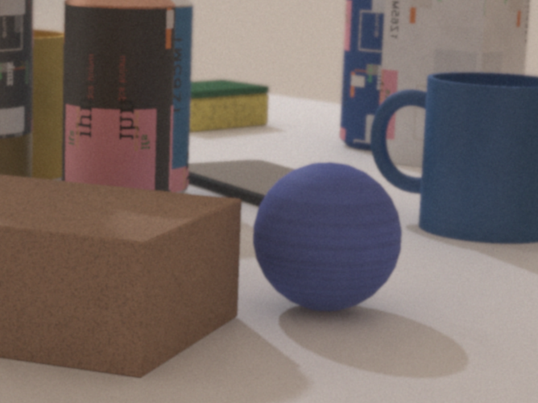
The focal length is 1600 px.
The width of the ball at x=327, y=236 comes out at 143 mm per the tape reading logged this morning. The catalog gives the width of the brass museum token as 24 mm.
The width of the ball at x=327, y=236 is 143 mm.
